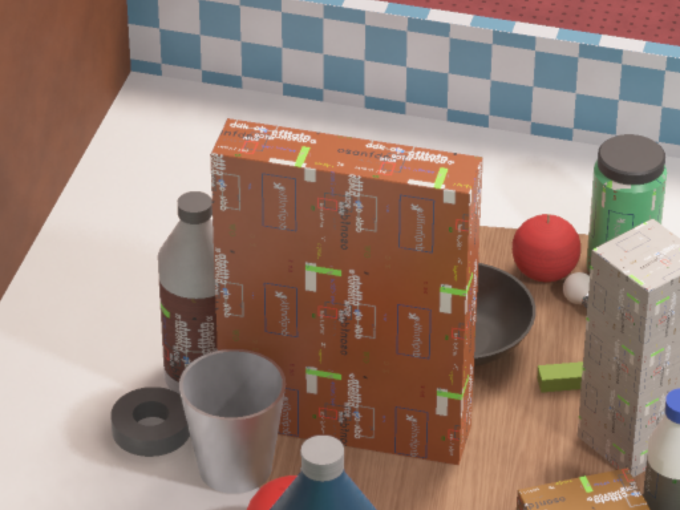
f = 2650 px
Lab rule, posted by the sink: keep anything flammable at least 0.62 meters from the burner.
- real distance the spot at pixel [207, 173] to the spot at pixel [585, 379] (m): 0.52
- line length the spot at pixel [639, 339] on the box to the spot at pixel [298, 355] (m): 0.29
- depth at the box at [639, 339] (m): 2.18
